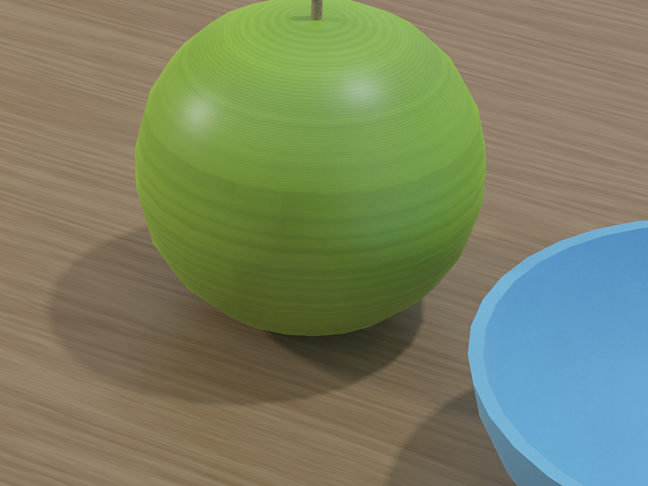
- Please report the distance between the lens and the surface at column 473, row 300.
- Around 48.1 cm
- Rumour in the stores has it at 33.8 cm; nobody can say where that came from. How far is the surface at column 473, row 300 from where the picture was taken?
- Around 48.1 cm
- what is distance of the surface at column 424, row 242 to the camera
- Around 43.4 cm
